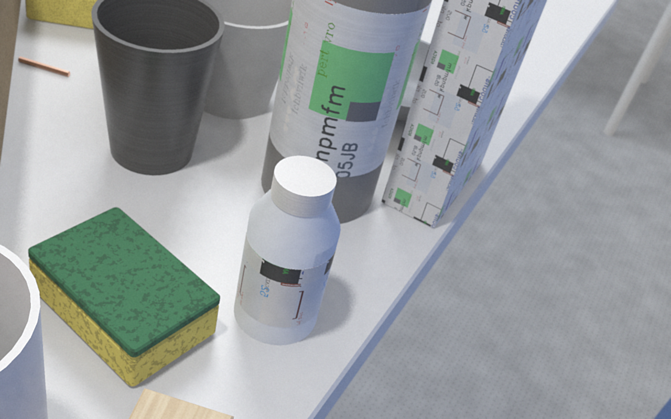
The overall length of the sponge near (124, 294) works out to 9 cm.
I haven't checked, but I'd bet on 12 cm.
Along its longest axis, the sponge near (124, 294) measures 9 cm.
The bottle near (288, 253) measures 4.5 cm across.
